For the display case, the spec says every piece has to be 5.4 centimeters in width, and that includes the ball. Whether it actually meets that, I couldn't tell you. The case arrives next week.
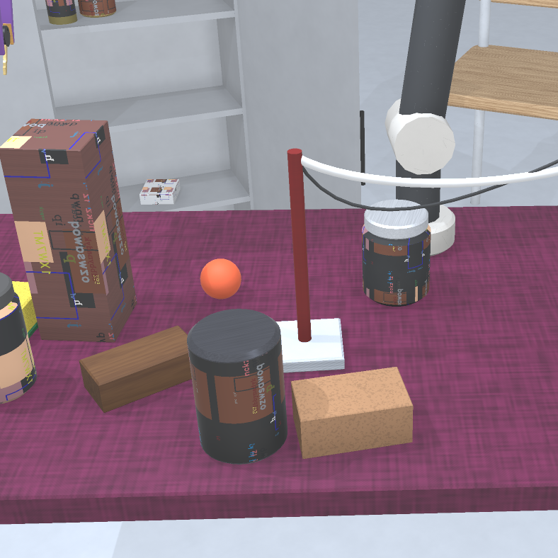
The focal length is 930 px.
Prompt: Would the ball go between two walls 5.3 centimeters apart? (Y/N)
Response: Y.

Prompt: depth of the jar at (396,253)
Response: 93.8 centimeters.

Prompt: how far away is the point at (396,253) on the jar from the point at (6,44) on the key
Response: 44.1 centimeters.

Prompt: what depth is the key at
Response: 92.5 centimeters.

